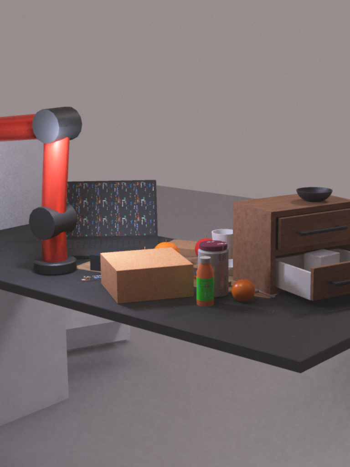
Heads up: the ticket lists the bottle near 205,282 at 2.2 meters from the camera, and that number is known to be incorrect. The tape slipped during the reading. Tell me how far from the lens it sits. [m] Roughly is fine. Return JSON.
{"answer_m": 2.4}

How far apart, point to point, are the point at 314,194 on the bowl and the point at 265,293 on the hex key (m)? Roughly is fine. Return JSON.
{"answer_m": 0.3}

